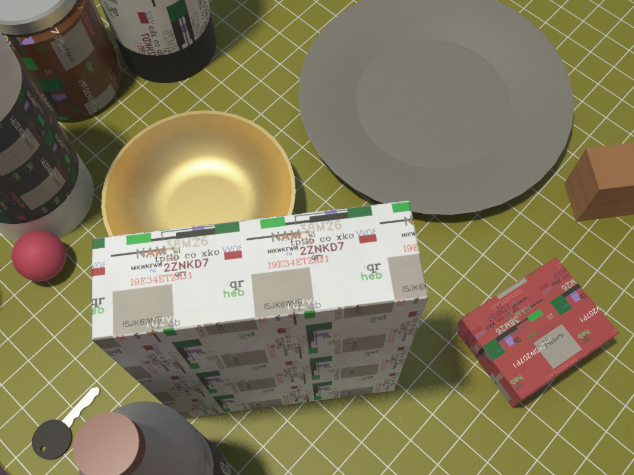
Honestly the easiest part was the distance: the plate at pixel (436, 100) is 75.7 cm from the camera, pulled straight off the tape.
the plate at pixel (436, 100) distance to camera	75.7 cm
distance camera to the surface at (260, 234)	42.5 cm
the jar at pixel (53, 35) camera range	64.5 cm
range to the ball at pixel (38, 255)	65.1 cm
